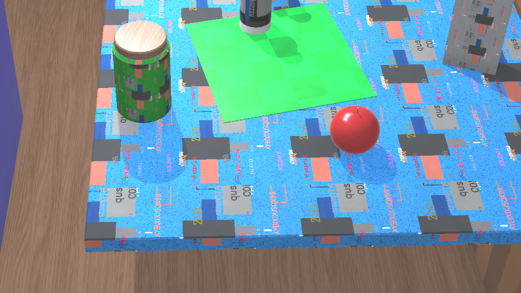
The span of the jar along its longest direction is 0.5 feet.
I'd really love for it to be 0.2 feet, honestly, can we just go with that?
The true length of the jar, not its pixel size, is 0.5 feet.
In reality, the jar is 0.3 feet wide.
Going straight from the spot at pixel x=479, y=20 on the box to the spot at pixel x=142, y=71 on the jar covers 1.8 feet.
